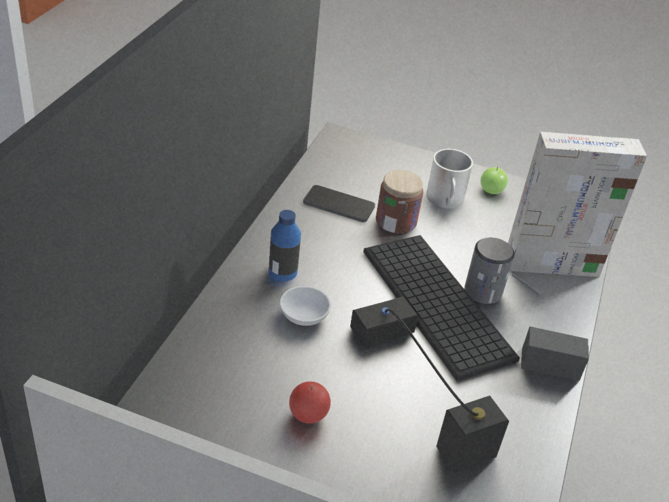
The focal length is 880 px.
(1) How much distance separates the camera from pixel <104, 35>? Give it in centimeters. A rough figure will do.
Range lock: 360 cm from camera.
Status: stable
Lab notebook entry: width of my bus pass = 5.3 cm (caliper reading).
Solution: 360 cm
